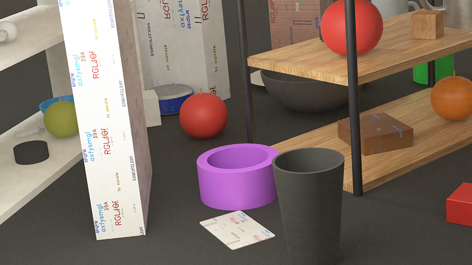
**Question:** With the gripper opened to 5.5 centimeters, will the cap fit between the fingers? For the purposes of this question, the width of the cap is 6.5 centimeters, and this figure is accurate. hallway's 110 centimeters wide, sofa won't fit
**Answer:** No.

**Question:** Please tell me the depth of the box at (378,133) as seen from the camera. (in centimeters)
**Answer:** 143.3 centimeters.

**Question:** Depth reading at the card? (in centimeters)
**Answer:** 121.7 centimeters.

